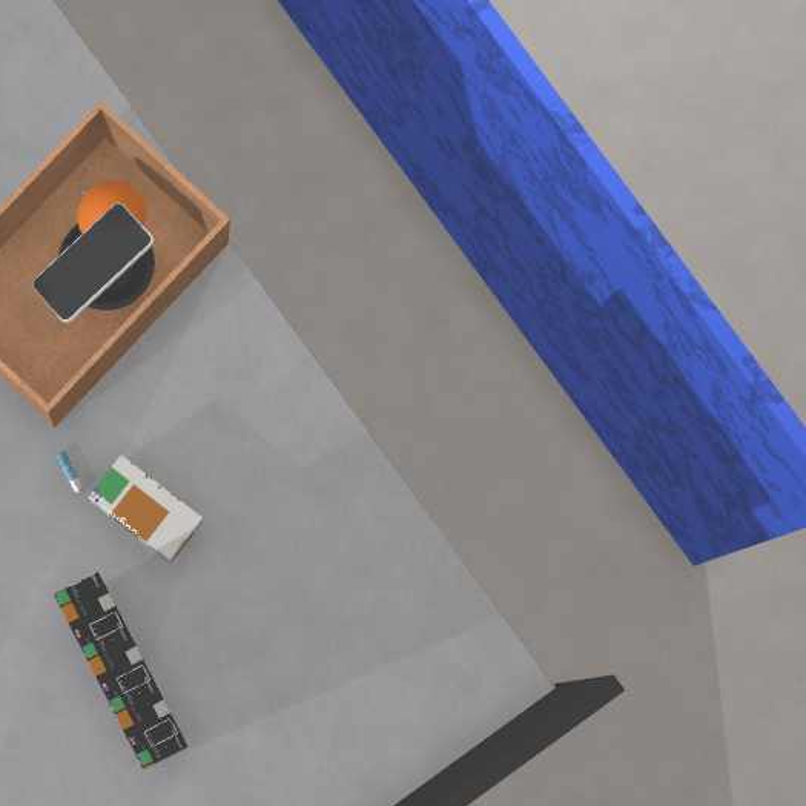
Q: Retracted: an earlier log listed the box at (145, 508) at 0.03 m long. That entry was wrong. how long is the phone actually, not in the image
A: 0.14 m.
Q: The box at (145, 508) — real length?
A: 0.12 m.
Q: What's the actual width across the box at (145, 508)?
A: 0.06 m.
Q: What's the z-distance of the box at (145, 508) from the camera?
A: 3.52 m.
